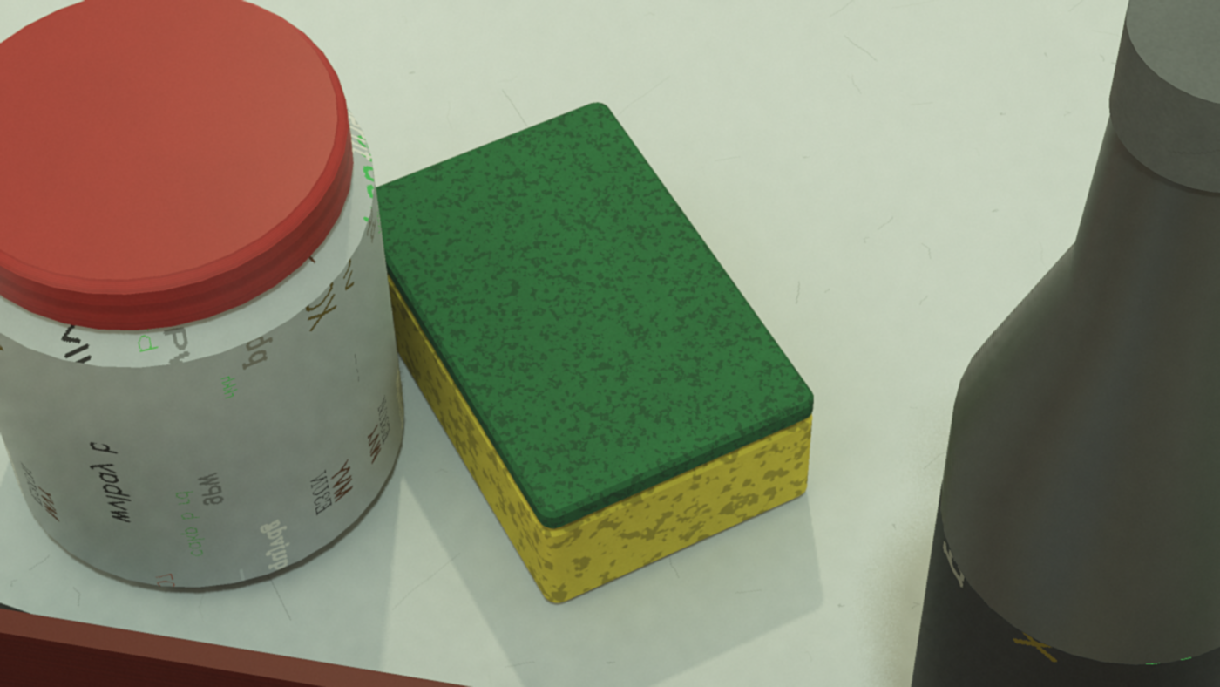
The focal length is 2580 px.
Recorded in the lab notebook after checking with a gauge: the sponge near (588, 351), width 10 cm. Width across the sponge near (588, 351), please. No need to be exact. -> 10 cm
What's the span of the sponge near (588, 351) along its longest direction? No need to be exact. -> 15 cm
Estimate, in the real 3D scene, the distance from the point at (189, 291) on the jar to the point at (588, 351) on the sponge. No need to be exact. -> 14 cm
